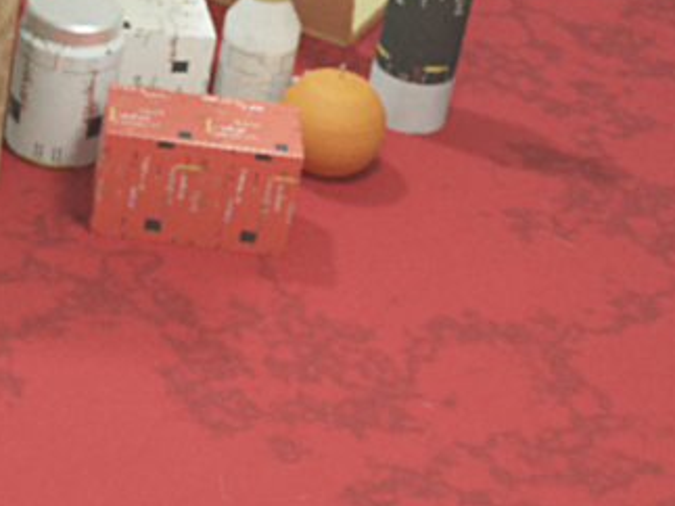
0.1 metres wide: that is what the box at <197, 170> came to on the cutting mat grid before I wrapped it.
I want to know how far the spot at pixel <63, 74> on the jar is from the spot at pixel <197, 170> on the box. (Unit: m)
0.09 metres
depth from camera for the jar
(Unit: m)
1.19 metres
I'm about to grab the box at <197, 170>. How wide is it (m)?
0.1 metres
